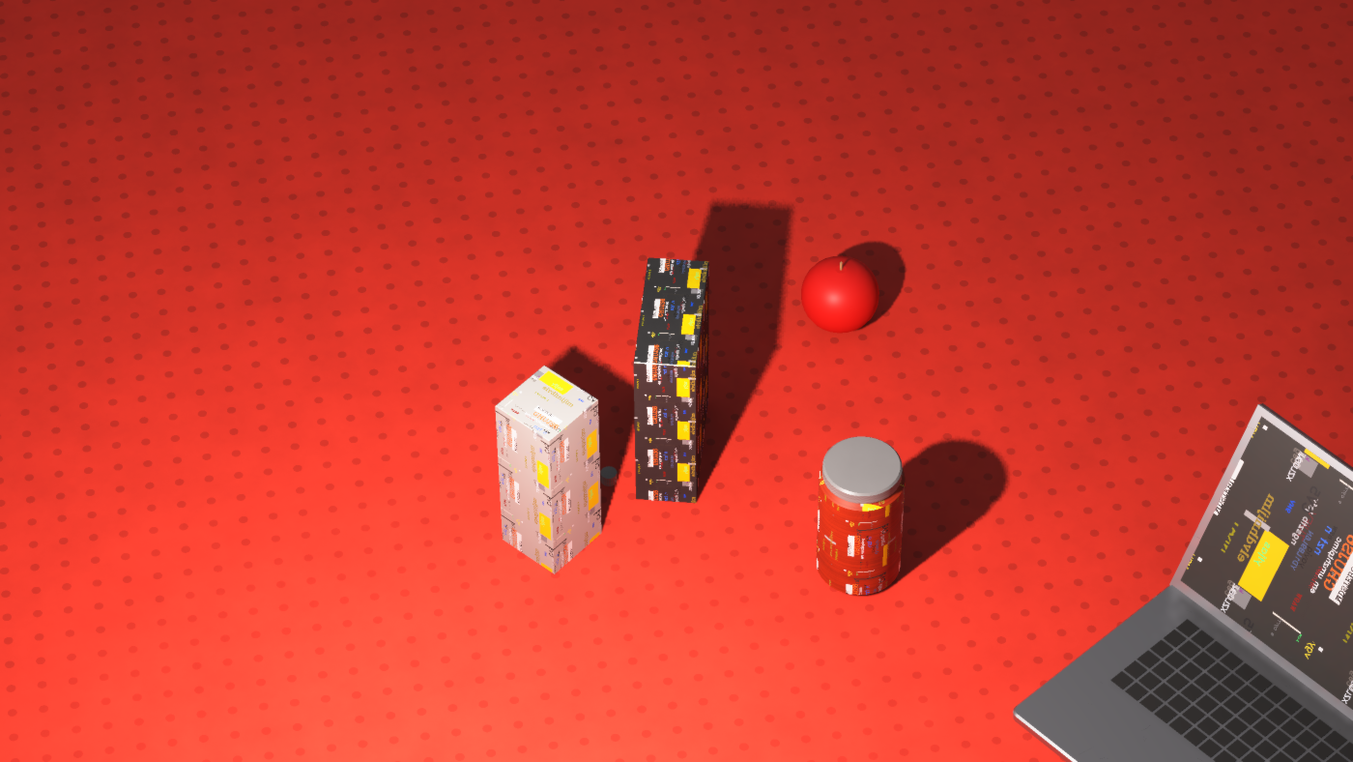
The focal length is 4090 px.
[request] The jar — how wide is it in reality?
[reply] Around 0.08 metres, I'd say.
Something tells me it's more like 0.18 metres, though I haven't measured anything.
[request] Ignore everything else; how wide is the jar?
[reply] Close to 0.08 metres.
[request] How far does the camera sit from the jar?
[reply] Around 3.97 metres.
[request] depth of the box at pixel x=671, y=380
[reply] It's roughly 4.02 metres from the lens.
